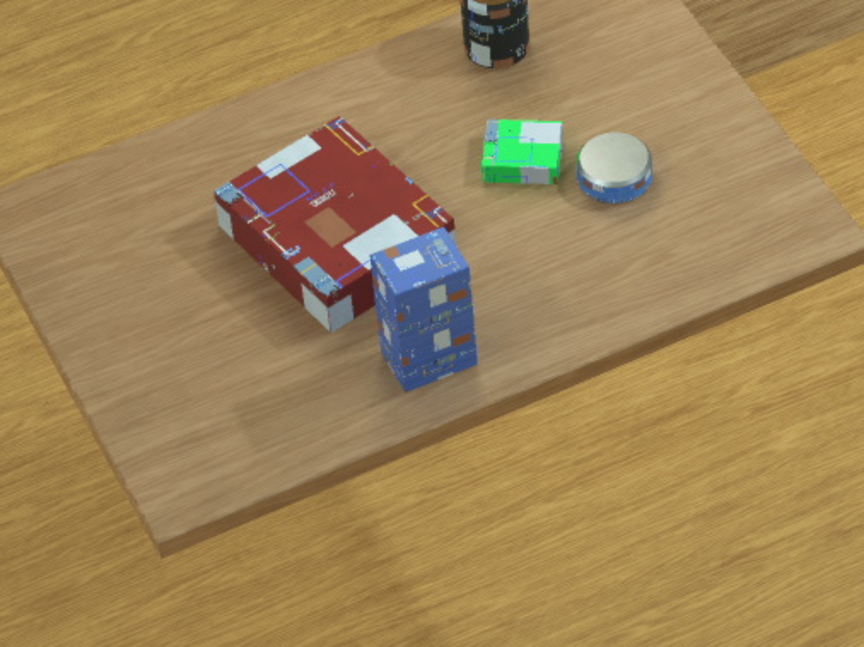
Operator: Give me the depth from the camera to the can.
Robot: 12.9 ft.
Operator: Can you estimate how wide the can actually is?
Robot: 0.3 ft.
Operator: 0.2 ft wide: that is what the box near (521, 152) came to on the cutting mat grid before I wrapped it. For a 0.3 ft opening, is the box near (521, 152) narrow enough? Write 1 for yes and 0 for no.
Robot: 1
